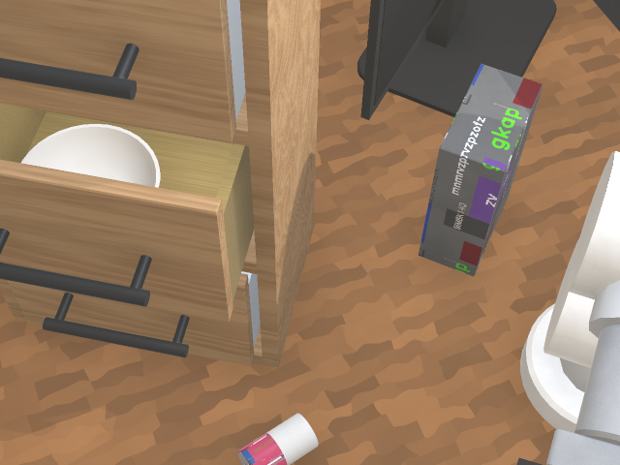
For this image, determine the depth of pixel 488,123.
roughly 32.8 in
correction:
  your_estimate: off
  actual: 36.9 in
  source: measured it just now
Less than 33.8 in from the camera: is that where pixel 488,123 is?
no
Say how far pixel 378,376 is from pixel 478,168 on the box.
roughly 9.4 in
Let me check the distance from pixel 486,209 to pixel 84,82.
roughly 19 in
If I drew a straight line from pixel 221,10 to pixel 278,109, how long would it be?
roughly 5.1 in
